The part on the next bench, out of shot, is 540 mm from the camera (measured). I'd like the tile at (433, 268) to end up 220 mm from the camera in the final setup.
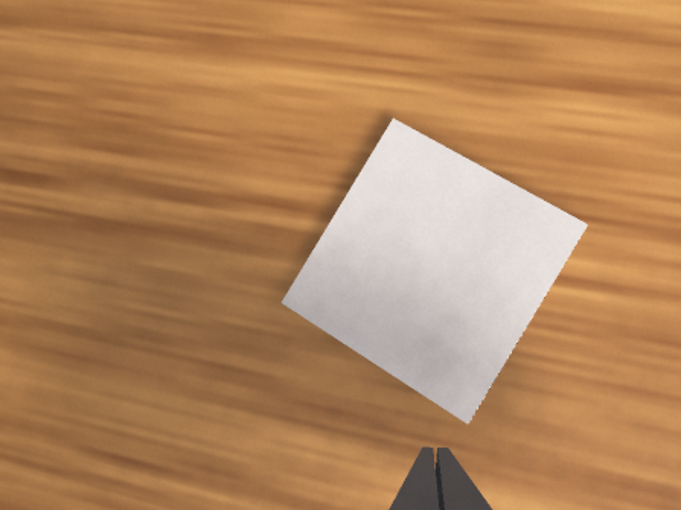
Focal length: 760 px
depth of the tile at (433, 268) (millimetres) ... 201
